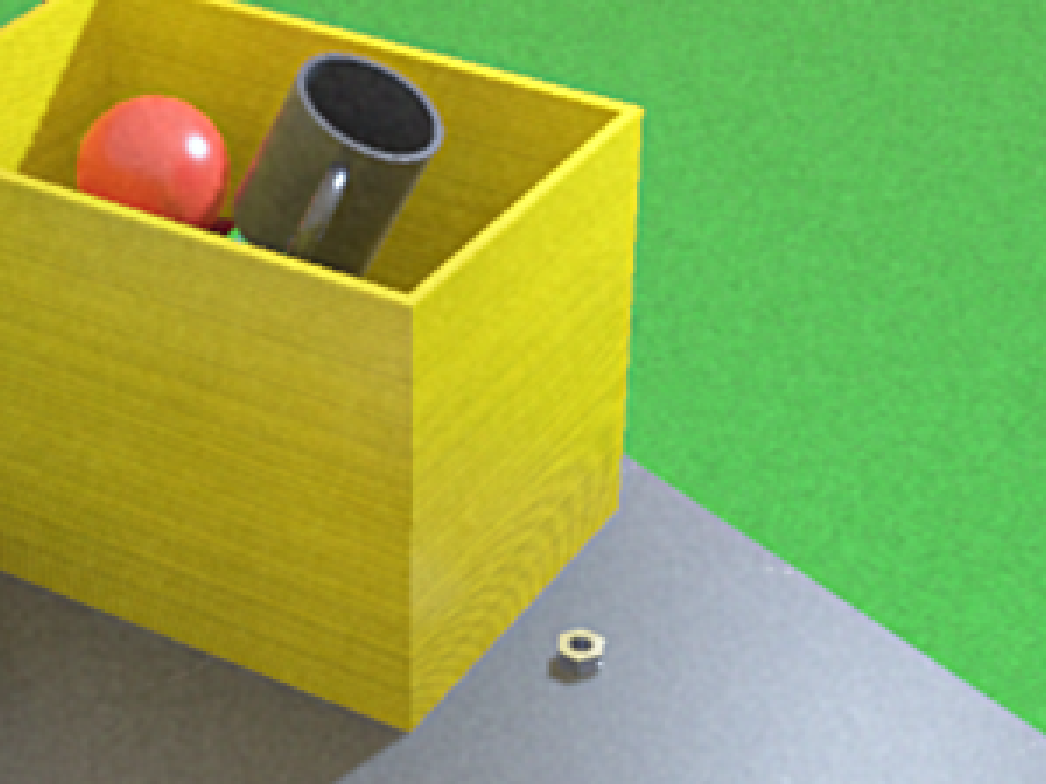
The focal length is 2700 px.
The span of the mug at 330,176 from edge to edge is 66 millimeters.
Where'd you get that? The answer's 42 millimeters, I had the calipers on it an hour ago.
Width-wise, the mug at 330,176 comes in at 42 millimeters.
